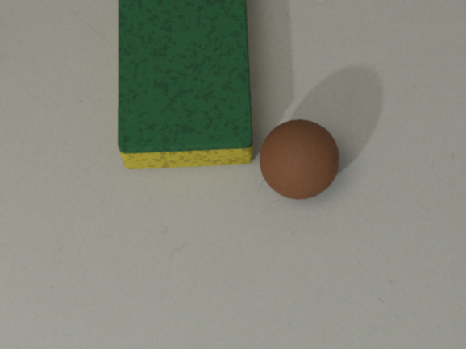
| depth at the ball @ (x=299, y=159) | 48.5 cm. |
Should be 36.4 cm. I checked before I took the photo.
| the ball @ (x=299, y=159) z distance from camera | 36.4 cm. |
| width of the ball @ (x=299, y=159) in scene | 2.9 cm. |
